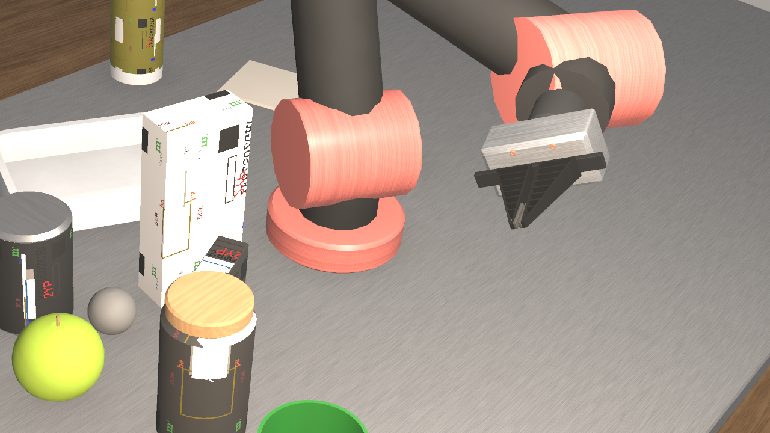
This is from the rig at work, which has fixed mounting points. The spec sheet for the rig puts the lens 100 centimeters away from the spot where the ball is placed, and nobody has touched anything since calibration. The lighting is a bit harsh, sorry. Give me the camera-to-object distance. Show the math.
Distance from the camera = 100.0 cm (from the question)
So the depth is 100.0 cm.
